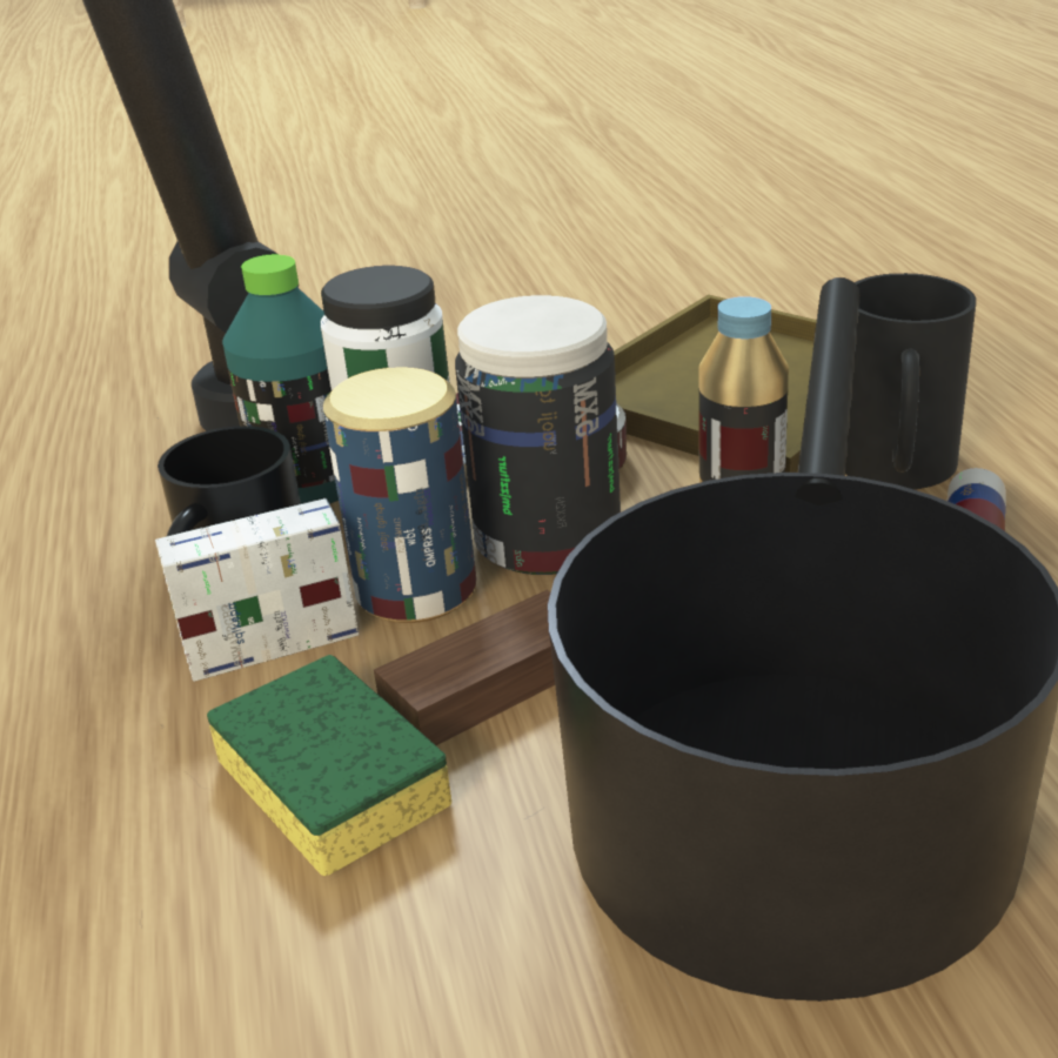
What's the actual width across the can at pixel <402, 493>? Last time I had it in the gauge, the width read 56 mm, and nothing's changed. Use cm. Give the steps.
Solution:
Actual span ≈ 5.6 cm (as stated)
So the width is 5.6 cm.
